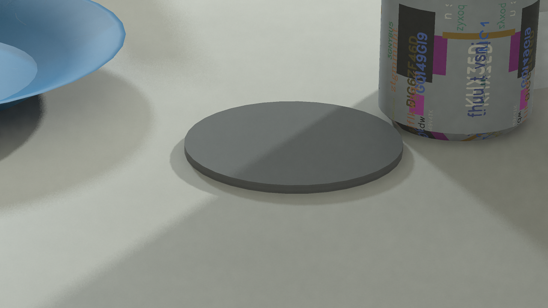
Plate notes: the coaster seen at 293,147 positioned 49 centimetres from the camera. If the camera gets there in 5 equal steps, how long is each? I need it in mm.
98
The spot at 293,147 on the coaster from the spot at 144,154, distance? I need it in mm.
48
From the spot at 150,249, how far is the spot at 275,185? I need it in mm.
52
